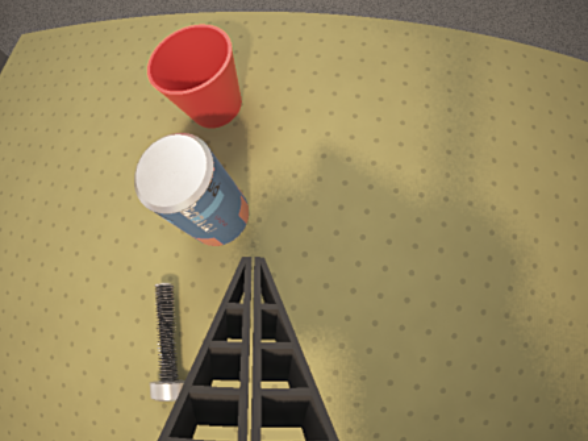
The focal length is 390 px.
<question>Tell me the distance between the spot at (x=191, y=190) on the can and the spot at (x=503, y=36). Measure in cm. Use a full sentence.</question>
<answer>From the spot at (x=191, y=190) on the can to the spot at (x=503, y=36) it is 139 cm.</answer>
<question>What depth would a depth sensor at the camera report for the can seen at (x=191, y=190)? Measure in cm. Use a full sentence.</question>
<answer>Seen from the camera, the can seen at (x=191, y=190) lies at a depth of 27 cm.</answer>
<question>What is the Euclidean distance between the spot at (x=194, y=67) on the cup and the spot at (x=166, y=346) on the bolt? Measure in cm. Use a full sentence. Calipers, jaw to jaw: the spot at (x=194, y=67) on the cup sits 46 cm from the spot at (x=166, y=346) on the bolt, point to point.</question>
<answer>The 3D distance between the spot at (x=194, y=67) on the cup and the spot at (x=166, y=346) on the bolt comes to 46 cm.</answer>
